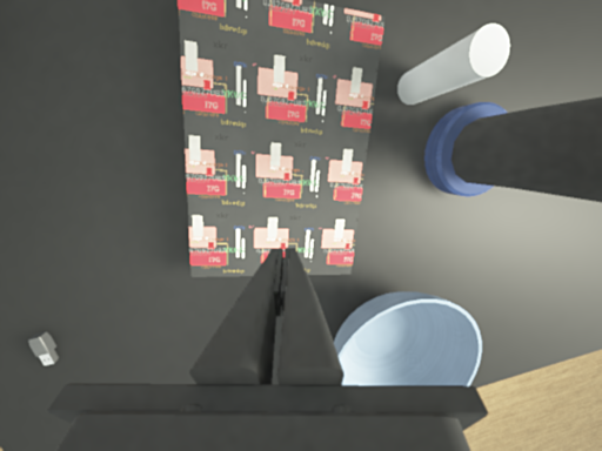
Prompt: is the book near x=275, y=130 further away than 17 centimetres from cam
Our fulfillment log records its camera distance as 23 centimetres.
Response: yes

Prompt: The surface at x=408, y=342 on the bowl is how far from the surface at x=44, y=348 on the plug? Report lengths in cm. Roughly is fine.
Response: It comes to 46 centimetres.

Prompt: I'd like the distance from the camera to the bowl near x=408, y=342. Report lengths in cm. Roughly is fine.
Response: That's 36 centimetres.

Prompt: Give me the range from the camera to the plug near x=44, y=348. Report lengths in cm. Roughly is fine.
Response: Depth: 26 centimetres.

